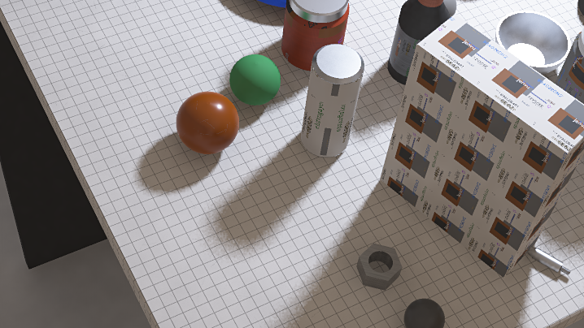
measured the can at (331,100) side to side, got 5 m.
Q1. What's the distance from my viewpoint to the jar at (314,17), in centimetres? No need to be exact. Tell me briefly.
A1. About 109 centimetres from the camera.

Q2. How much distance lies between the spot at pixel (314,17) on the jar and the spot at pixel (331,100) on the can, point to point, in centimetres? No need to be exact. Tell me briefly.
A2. Estimated: 13 centimetres.

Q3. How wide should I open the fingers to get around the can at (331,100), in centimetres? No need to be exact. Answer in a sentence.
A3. I think there's been a mix-up: it looks like 5 centimetres, not 5 m.

